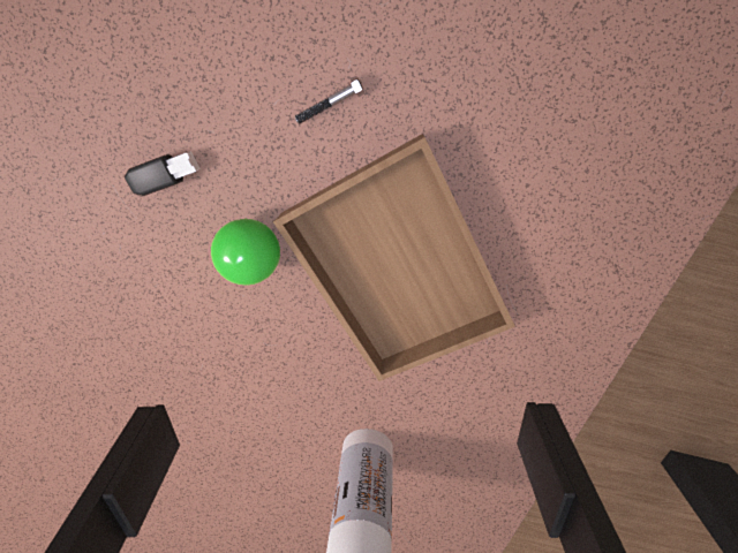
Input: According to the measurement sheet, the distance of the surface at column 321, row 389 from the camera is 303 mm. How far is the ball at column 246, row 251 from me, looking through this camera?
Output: About 220 mm
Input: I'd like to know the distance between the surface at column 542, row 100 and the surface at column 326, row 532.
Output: About 385 mm
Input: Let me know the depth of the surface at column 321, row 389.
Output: 303 mm
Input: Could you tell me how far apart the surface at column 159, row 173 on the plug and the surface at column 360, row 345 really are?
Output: About 154 mm
